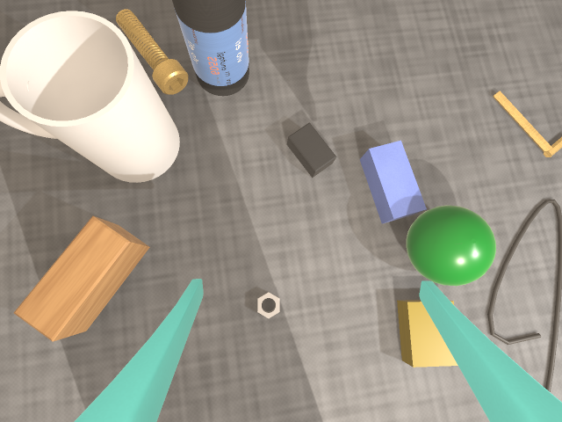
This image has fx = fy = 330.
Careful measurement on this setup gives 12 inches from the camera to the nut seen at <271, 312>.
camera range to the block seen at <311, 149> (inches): 13
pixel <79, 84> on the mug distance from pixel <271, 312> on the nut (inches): 10
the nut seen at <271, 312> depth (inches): 12
